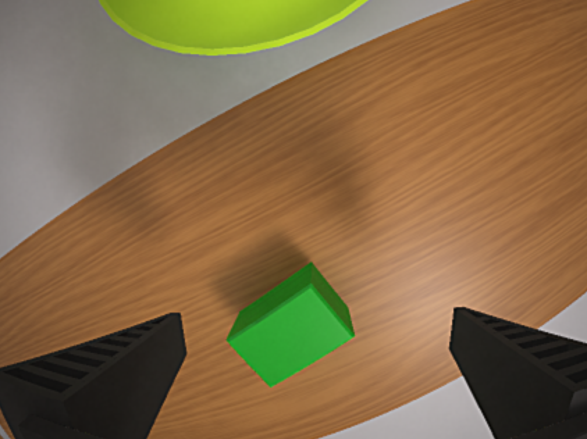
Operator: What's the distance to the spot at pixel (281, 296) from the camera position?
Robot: 16.2 cm
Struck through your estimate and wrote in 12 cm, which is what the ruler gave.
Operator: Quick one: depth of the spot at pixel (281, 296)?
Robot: 12 cm
